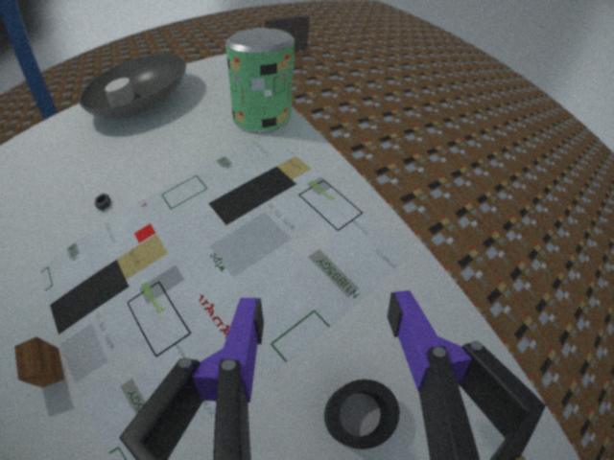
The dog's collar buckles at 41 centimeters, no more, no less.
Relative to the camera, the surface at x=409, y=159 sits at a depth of 176 centimeters.
